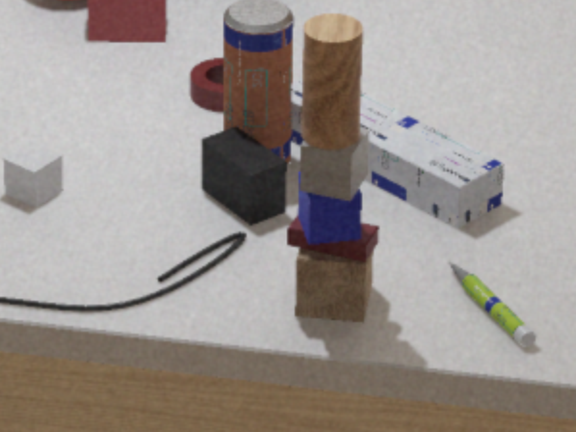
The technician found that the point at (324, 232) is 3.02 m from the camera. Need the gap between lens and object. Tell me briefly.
Depth: 3.02 m.
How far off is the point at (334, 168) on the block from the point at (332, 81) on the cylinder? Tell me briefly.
0.09 m
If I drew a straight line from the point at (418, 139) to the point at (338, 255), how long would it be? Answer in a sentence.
It comes to 0.27 m.
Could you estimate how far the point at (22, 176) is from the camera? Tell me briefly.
3.23 m from the camera.
